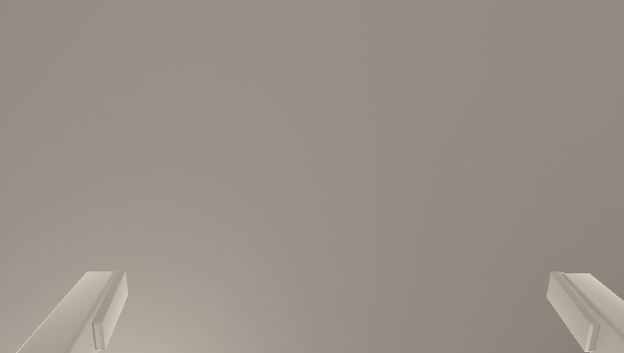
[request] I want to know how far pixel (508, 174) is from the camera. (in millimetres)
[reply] Around 145 mm.
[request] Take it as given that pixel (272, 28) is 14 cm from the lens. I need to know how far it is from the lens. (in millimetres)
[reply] 140 mm.
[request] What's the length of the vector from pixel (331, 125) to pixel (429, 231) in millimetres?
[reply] Around 37 mm.
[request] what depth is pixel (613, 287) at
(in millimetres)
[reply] Around 168 mm.
